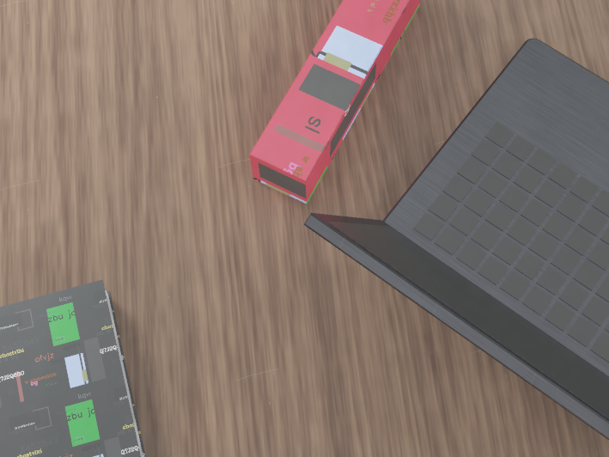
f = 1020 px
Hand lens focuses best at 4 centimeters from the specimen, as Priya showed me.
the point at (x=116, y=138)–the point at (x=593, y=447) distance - 42 centimeters
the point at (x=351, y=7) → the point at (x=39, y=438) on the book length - 39 centimeters
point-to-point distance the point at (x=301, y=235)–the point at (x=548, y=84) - 23 centimeters
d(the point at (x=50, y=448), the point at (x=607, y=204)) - 43 centimeters
